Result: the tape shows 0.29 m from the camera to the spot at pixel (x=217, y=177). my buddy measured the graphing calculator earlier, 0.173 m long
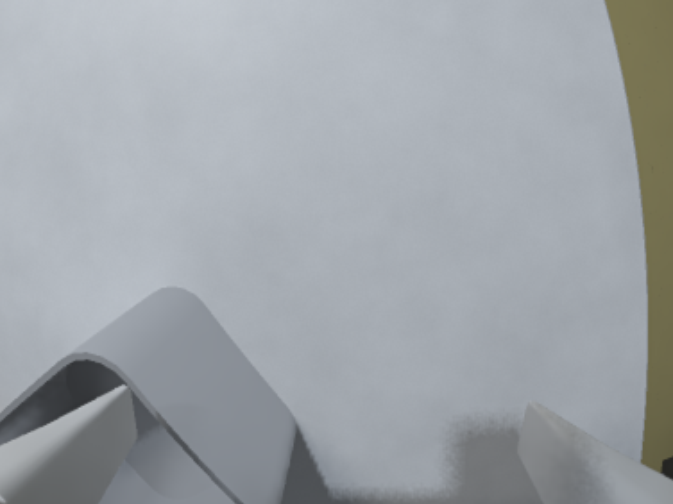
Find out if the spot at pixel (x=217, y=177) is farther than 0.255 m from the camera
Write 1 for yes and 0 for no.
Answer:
1
